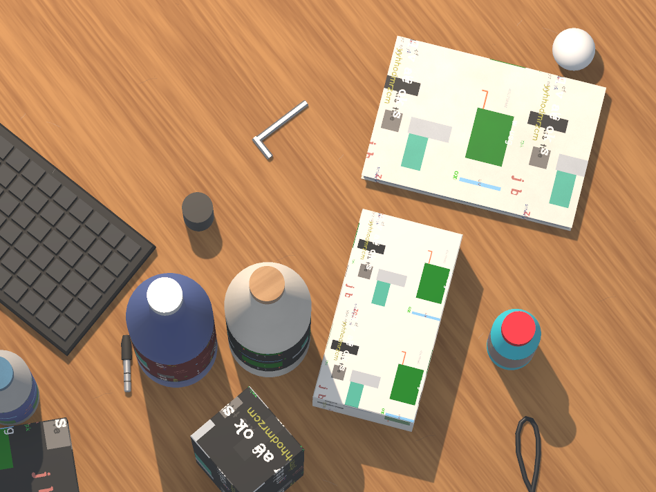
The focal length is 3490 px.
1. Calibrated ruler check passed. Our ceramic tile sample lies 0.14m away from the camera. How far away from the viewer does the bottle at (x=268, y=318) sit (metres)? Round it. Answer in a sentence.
Along the camera's viewing axis, the bottle at (x=268, y=318) is 3m out.
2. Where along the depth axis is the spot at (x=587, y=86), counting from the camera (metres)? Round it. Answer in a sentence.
In camera coordinates, the spot at (x=587, y=86) has a depth of 3.2m.
